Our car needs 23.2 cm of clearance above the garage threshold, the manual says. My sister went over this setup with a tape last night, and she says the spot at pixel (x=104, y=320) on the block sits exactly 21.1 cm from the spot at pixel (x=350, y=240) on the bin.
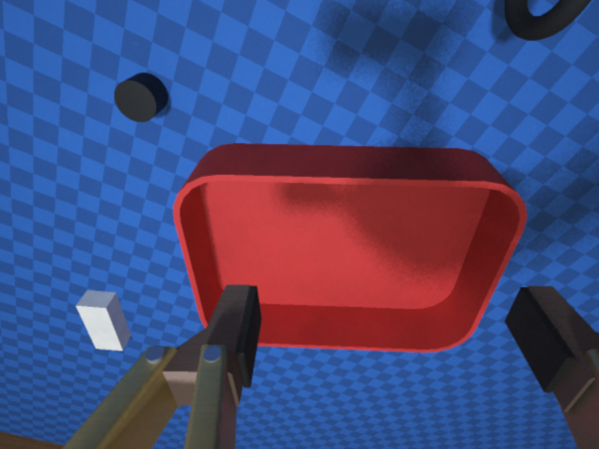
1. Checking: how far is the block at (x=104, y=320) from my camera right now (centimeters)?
28.3 centimeters
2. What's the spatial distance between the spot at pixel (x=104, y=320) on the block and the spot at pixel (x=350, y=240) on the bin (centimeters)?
21.1 centimeters
